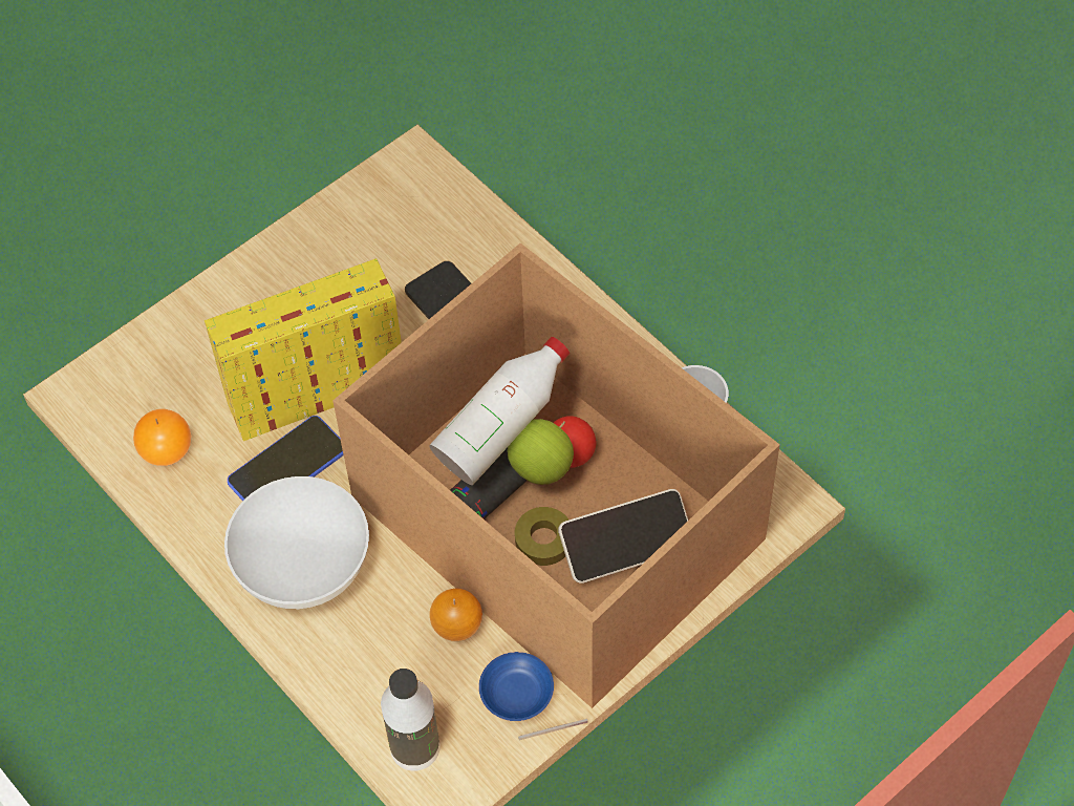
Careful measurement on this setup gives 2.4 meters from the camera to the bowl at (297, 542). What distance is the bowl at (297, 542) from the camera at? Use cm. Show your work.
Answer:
Depth: about 240.0 cm (from the question)
So the depth is 240.0 cm.
